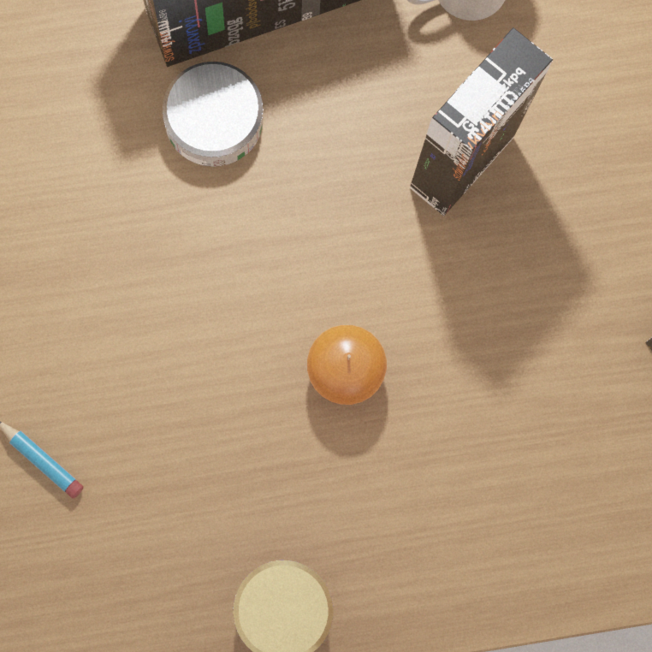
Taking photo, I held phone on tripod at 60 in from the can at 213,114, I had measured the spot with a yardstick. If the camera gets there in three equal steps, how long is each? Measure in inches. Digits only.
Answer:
20
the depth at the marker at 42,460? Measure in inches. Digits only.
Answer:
58.3
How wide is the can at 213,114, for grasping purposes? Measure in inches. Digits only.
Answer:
4.3
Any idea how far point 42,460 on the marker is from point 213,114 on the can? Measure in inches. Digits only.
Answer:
16.4
